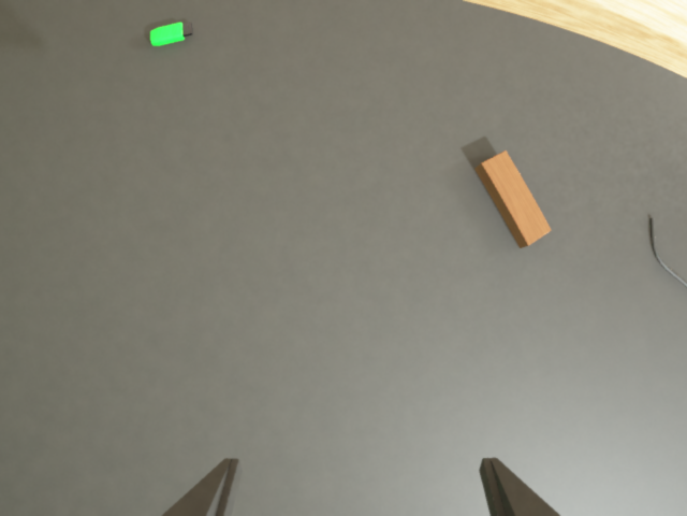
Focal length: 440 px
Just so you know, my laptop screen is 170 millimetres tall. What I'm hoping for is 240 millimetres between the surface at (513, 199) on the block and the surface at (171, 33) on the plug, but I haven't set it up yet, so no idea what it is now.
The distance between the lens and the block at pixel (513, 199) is 341 millimetres.
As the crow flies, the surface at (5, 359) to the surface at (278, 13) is 390 millimetres.
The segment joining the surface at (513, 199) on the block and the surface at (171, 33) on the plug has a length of 330 millimetres.
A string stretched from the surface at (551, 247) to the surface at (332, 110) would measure 224 millimetres.
